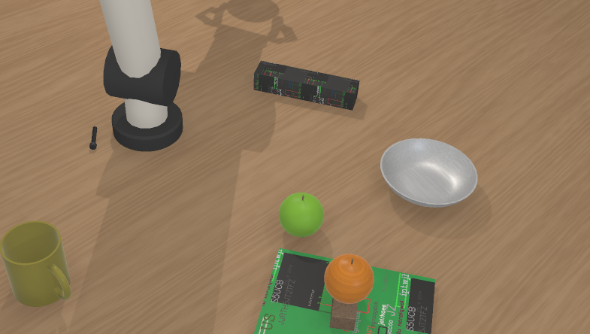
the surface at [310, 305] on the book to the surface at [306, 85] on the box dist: 50 centimetres.
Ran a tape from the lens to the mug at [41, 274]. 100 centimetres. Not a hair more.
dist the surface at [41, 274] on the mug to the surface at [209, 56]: 67.5 centimetres.
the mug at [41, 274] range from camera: 100 centimetres.
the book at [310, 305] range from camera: 106.3 centimetres.
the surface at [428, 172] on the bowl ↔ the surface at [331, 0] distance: 61.6 centimetres.
